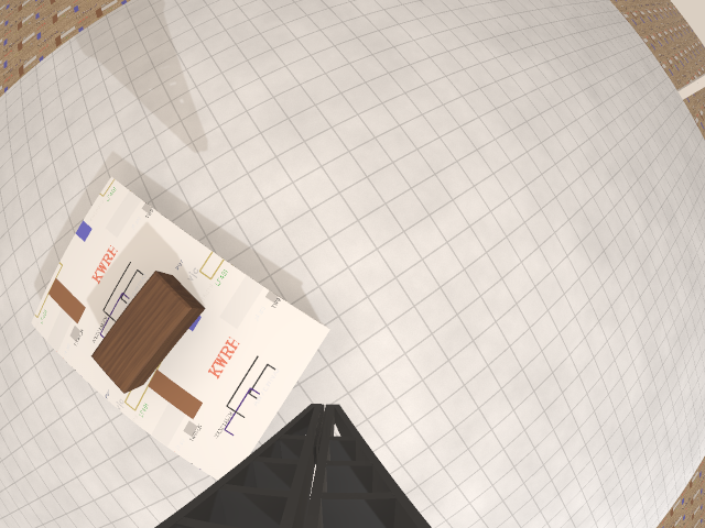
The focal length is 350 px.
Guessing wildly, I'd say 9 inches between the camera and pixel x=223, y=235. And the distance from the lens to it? The depth at pixel x=223, y=235 is 9.7 inches.
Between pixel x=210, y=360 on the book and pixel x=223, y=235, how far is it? The vector from pixel x=210, y=360 on the book to pixel x=223, y=235 has a length of 3.6 inches.
